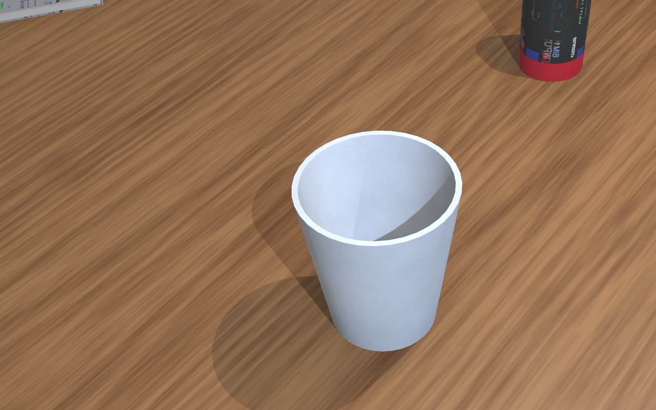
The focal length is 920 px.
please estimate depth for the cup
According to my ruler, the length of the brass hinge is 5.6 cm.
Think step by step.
Real size ≈ 11.1 cm
Opposite edges: (345, 338), (388, 131)
Apparent size = √((388 − 345)² + (338 − 131)²) = 211 px
Depth = focal length × real size / apparent size = 920 × 11.1 / 211 = 48.4 cm
